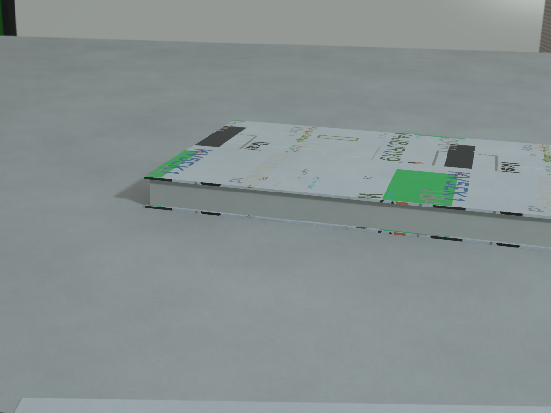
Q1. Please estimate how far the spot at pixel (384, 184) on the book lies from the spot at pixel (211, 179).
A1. 68 mm

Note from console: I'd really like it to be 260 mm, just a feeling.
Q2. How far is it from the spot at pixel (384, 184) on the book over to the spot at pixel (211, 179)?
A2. 68 mm

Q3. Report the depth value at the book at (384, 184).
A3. 321 mm

